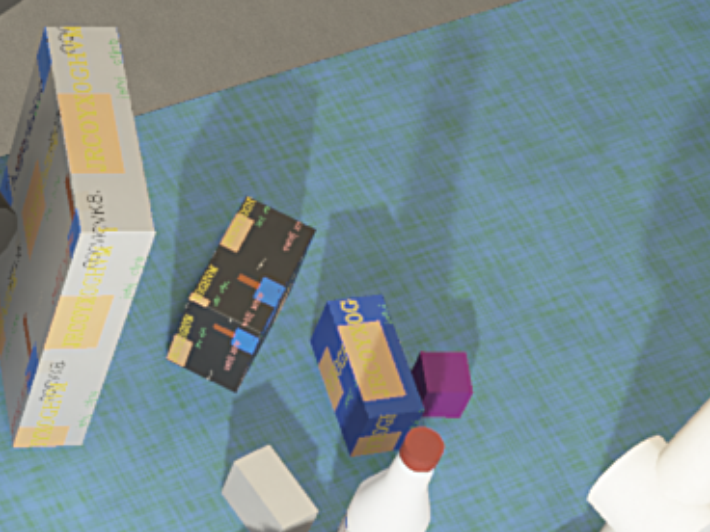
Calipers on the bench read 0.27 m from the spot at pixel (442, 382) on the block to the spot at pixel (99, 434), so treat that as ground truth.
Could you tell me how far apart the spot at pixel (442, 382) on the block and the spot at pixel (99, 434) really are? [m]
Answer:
0.27 m
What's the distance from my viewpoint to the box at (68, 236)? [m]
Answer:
2.22 m
